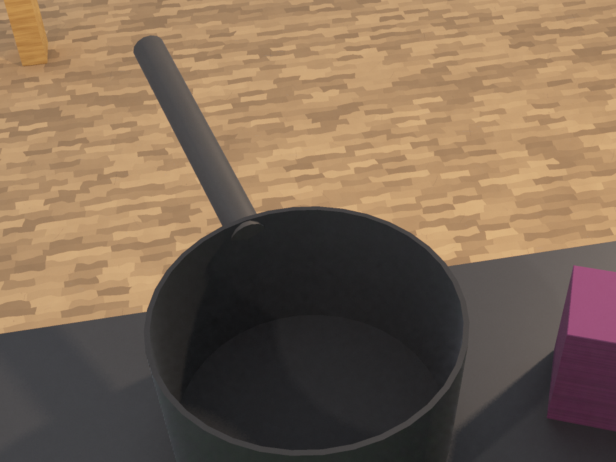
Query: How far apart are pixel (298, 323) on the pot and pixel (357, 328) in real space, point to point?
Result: 1.5 inches.
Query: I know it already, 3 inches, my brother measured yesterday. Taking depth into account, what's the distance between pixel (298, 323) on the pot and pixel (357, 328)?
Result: 3 inches.
